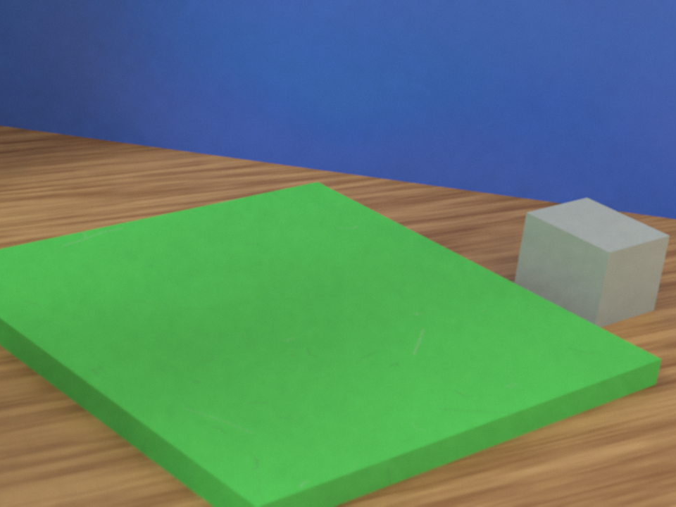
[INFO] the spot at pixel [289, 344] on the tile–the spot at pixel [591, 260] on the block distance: 7.3 cm.
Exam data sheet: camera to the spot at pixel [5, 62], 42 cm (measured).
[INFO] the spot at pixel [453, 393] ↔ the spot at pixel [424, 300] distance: 4 cm.
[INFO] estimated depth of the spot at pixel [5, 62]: 42 cm.
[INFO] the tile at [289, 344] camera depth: 32 cm.
